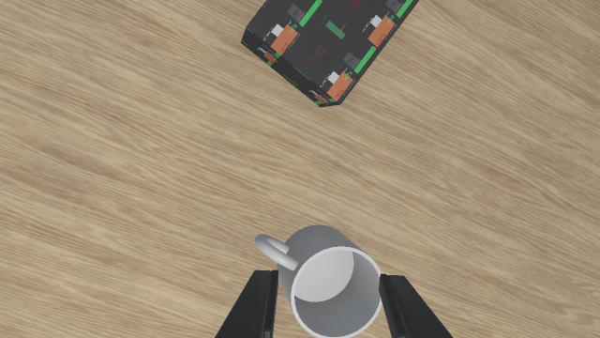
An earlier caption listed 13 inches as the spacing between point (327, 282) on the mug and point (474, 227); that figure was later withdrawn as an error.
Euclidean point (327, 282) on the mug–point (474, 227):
7 inches
